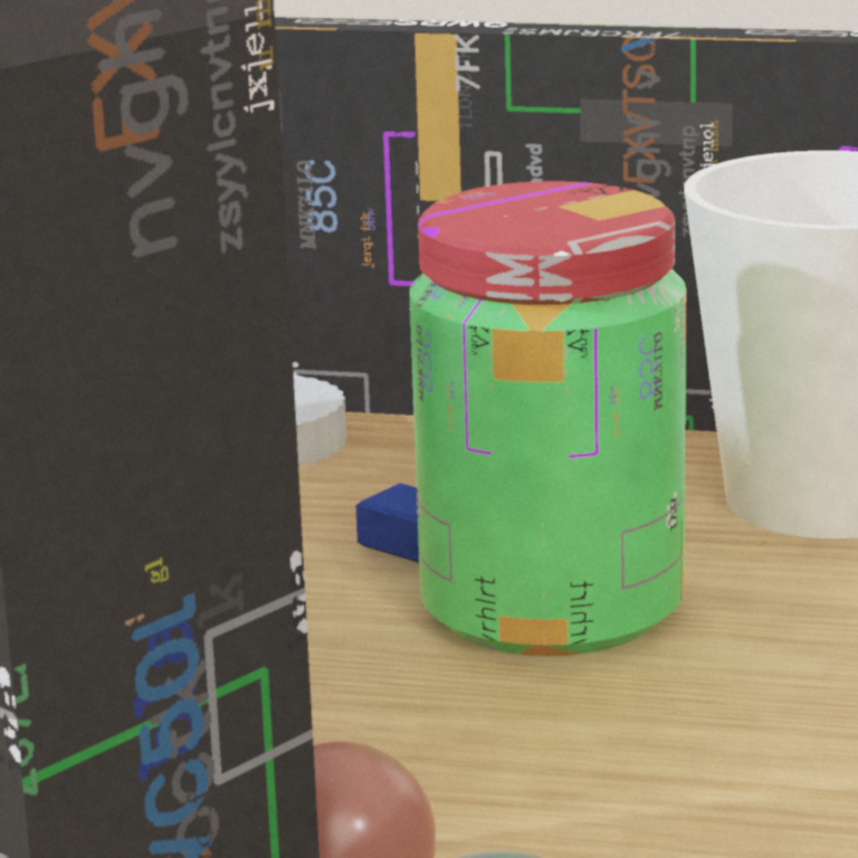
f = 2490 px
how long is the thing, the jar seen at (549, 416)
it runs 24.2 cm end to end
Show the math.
Real size ~ 24.2 cm (given)
There's nothing to calculate: the length is 24.2 cm.
